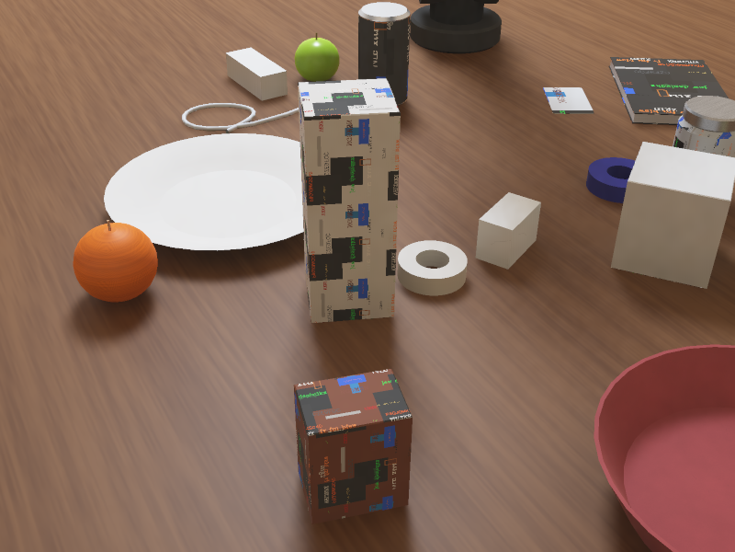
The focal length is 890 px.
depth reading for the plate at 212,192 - 38 inches
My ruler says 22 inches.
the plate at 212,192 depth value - 22 inches
